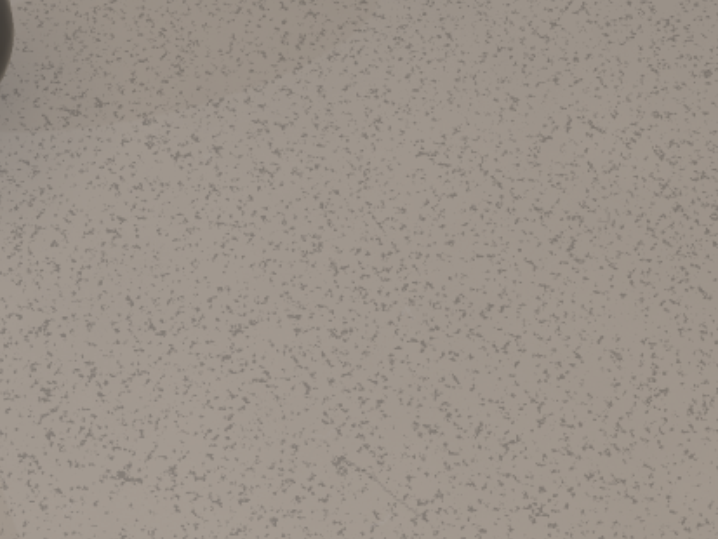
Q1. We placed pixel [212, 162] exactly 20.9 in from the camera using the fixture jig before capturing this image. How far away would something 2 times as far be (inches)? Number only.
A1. 41.8

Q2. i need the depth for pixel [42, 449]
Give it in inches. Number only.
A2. 18.8

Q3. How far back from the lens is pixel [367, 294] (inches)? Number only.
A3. 20

